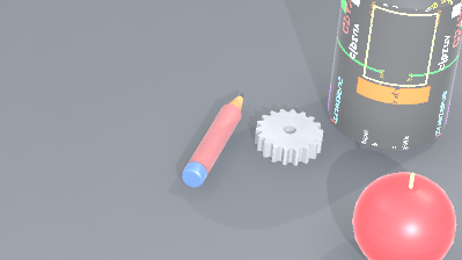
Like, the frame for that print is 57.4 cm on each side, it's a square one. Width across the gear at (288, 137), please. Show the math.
Distance ~ 104.6 cm
Edge pixels: (256, 133), (321, 140)
Apparent size = sqrt((321 - 256)**2 + (140 - 133)**2) = 65 px
Focal length ~ 1580 px
Physical size = distance * apparent size / focal length = 104.6 * 65 / 1580 = 4.3 cm
